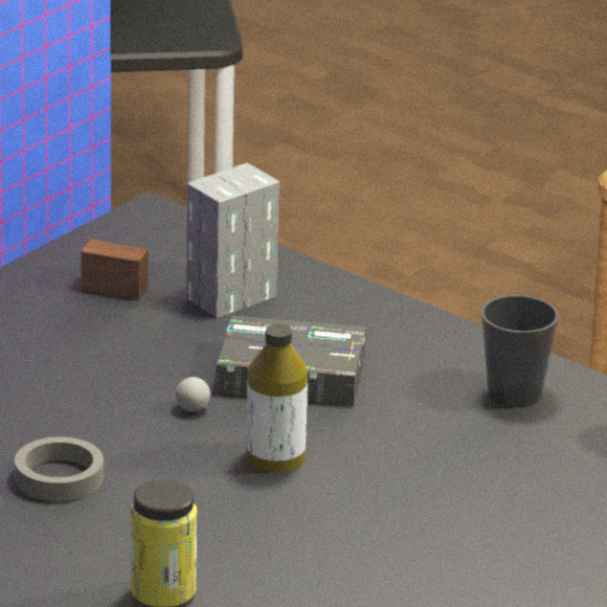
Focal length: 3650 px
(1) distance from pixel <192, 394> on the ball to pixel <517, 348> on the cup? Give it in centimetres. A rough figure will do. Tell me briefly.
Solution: Close to 38 centimeters.
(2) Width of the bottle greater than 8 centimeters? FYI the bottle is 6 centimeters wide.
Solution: No.
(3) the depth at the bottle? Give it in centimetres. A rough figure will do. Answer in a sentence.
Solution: That's 375 centimeters.
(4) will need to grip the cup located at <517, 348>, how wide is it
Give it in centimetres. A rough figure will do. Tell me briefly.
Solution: 7 centimeters
